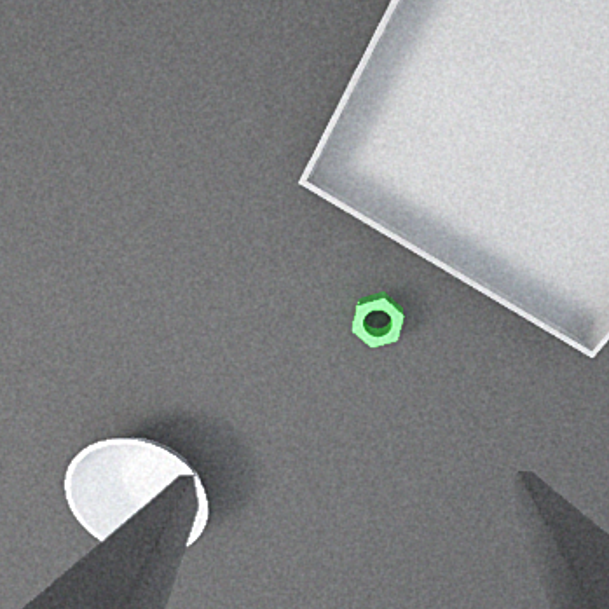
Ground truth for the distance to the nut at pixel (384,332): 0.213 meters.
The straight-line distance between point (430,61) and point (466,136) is 0.029 meters.
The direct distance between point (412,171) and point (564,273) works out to 0.074 meters.
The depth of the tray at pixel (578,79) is 0.178 meters.
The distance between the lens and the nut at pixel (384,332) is 0.213 meters.
